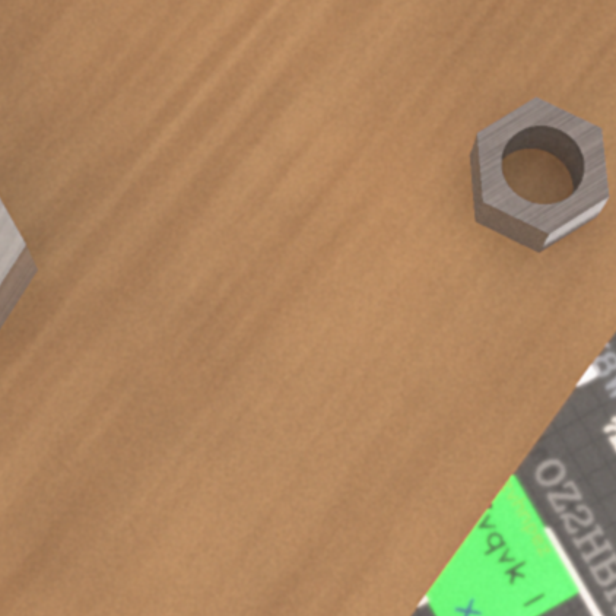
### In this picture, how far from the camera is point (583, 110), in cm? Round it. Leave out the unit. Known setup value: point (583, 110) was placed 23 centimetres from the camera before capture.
23

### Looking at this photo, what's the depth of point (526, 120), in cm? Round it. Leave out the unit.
22

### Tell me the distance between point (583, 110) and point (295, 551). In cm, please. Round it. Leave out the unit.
7

